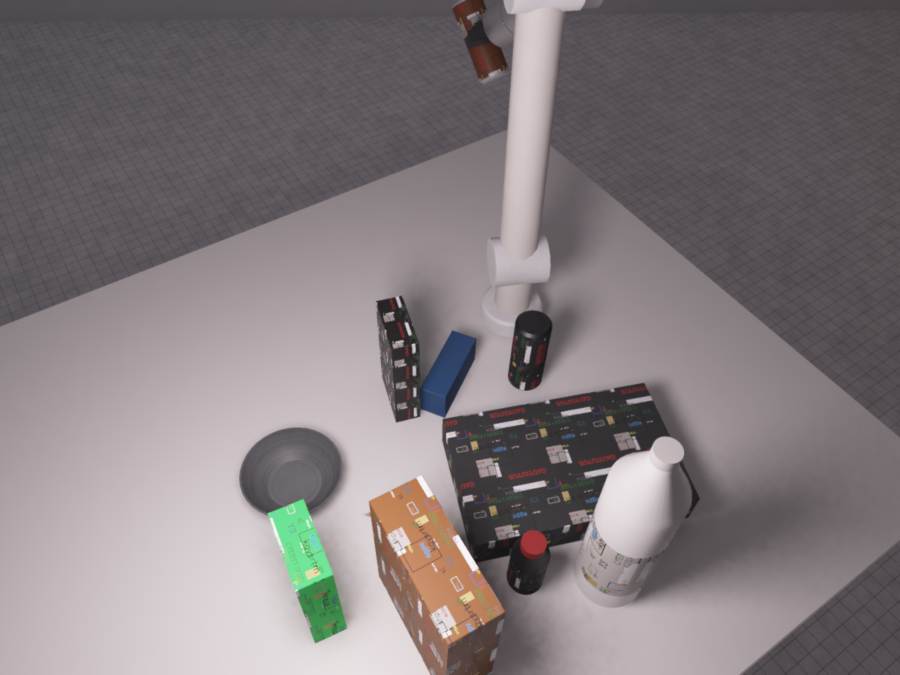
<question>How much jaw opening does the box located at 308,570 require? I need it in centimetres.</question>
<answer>About 4.1 cm.</answer>
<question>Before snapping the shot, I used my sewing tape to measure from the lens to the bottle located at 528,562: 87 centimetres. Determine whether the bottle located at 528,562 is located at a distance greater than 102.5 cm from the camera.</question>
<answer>No.</answer>
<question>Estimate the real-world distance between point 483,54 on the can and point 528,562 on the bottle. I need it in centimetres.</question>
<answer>About 81.2 cm.</answer>
